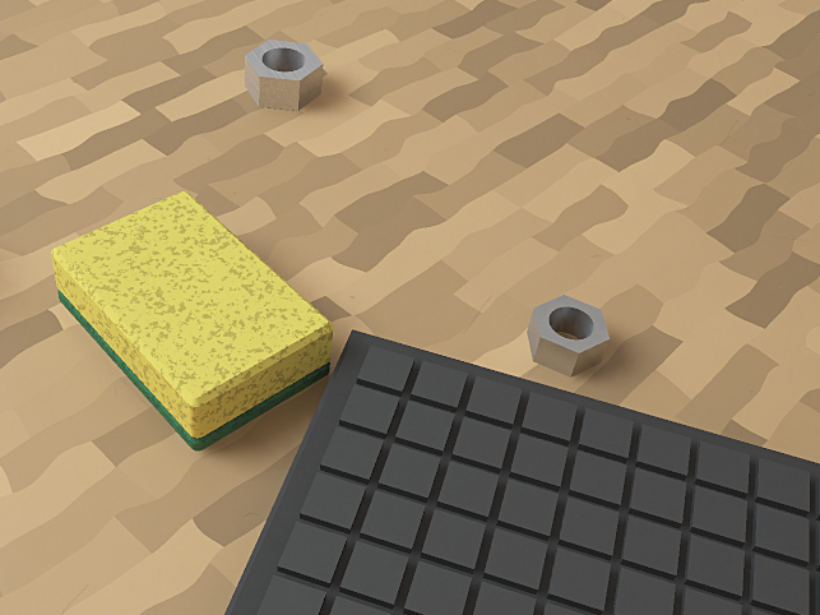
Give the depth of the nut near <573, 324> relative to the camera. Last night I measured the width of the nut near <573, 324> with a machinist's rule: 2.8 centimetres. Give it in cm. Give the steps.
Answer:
Physical span ~ 2.8 cm (from the question)
Edges: (531, 321), (604, 351)
Span in pixels = sqrt((604 - 531)**2 + (351 - 321)**2) = 79 px
Focal length ~ 1030 px
Depth = focal length * physical span / span in pixels = 1030 * 2.8 / 79 = 36.5 cm
